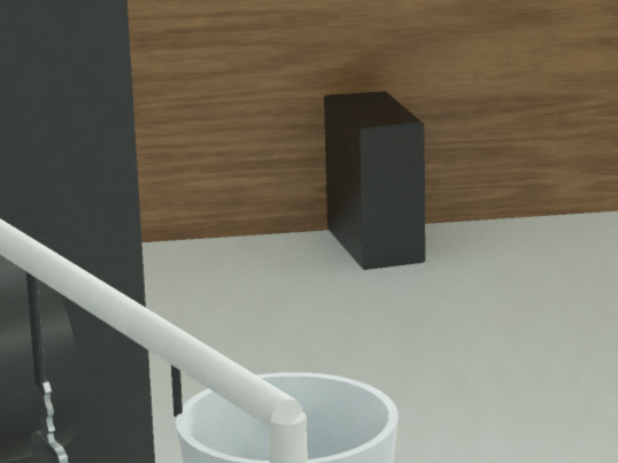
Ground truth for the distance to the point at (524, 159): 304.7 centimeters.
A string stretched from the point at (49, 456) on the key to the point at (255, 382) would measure 14.2 centimeters.
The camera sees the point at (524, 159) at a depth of 304.7 centimeters.
